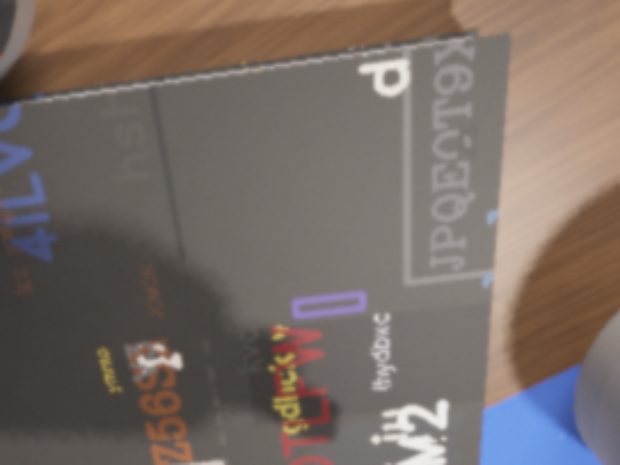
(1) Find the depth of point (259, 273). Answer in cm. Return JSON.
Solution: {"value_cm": 16.1}
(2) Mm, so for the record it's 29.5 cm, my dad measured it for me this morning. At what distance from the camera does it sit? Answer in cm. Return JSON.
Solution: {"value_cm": 29.5}
